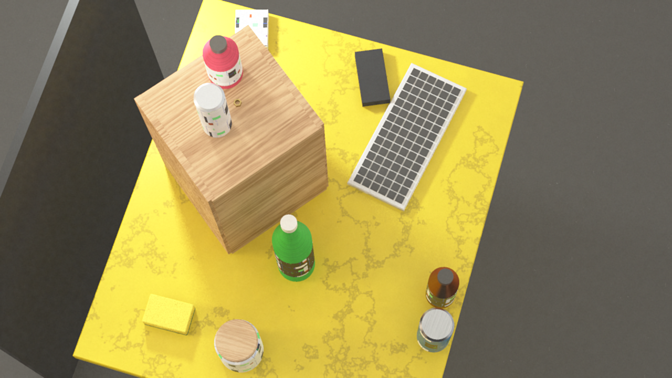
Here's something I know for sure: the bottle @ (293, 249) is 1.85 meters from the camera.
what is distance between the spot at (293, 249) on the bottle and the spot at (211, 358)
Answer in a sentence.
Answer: It comes to 0.26 meters.
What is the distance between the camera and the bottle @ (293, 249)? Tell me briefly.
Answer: Using the given value, 1.85 meters.
